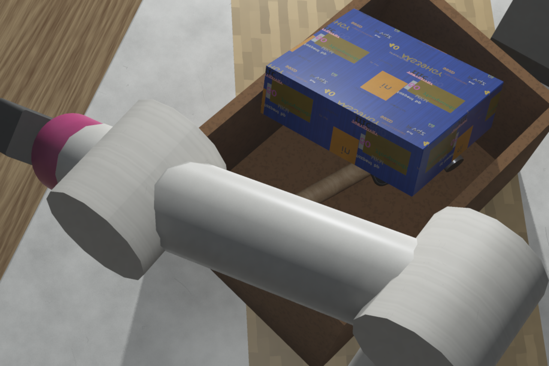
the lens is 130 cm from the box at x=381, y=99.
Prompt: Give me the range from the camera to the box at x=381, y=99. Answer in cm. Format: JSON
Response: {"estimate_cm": 130}

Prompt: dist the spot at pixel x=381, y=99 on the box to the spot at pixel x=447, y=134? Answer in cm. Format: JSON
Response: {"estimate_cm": 8.1}

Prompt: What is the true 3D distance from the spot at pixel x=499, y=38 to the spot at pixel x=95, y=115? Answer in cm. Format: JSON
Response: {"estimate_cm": 54.6}

